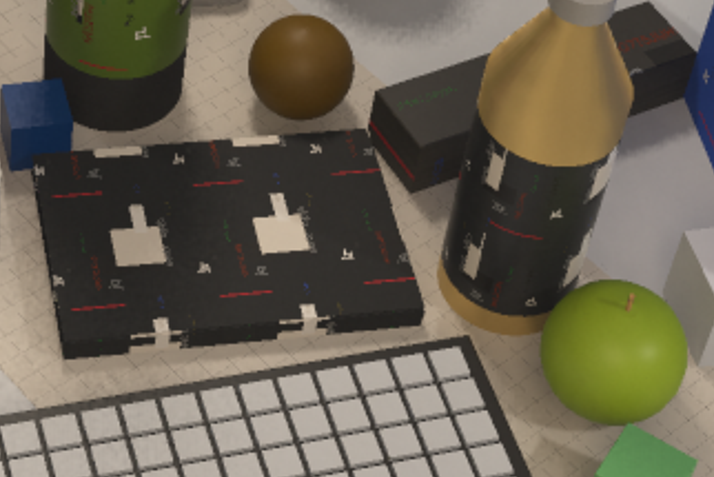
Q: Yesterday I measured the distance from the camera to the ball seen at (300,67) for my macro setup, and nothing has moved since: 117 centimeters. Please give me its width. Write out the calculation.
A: Depth = 117.0 cm (given)
Edges: (249, 66), (353, 66)
Size in pixels = 353 - 249 = 104 px
Focal length ~ 2220 px
Real size = depth * size in pixels / focal length = 117.0 * 104 / 2220 = 5.5 cm
